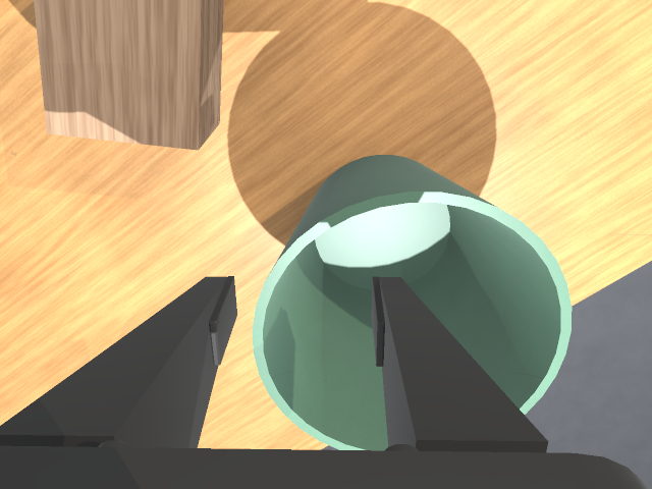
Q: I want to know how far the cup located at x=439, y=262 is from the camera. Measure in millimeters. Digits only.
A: 236
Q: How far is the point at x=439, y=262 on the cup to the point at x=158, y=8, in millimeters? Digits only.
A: 146
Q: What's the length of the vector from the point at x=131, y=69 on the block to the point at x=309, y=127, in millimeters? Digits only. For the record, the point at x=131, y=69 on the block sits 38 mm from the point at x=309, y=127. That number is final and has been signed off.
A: 38
